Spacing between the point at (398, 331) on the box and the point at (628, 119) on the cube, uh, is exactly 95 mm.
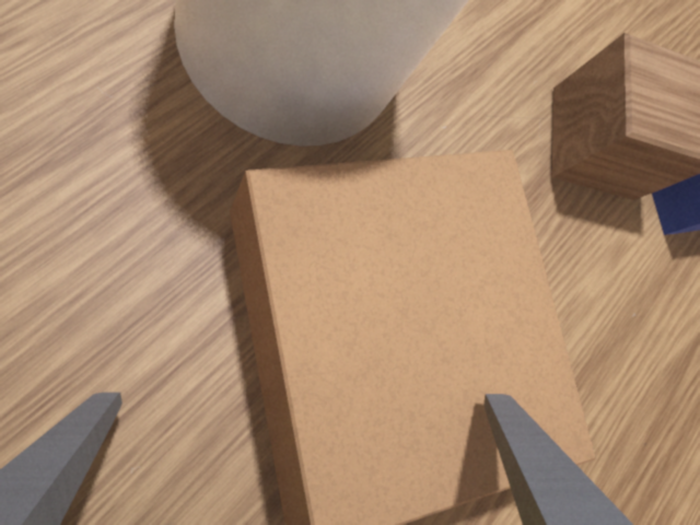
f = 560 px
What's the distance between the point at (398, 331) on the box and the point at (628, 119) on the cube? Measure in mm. 95 mm
